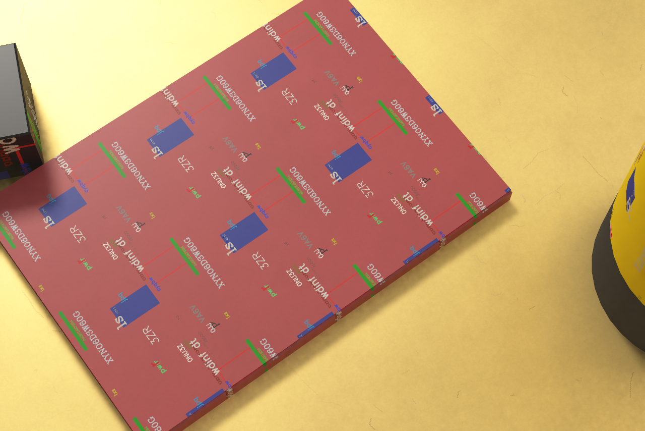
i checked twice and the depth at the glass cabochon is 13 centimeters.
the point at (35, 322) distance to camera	59.9 centimeters
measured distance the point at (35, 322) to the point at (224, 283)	8.3 centimeters
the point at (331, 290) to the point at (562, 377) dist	10.4 centimeters
